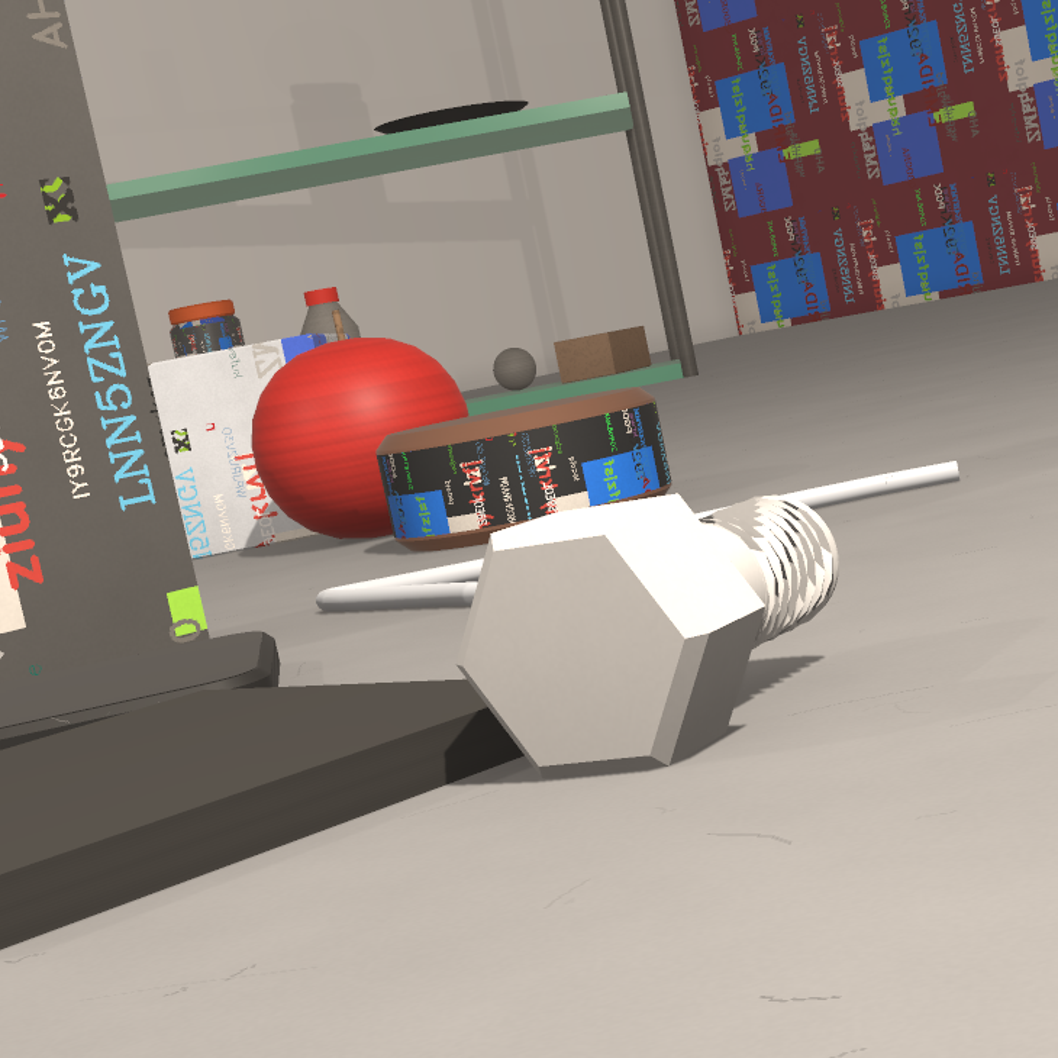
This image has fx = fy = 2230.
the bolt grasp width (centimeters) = 3.2
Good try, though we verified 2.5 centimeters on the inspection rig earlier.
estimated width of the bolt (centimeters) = 2.5
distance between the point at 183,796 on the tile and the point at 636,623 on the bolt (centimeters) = 4.5
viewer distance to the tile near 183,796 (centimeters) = 20.8
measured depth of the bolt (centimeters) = 20.6
